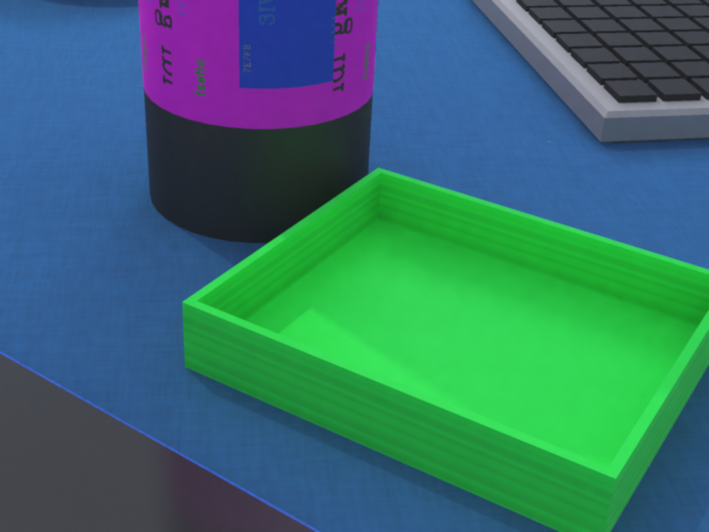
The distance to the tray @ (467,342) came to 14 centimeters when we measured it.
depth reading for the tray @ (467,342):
14 centimeters.
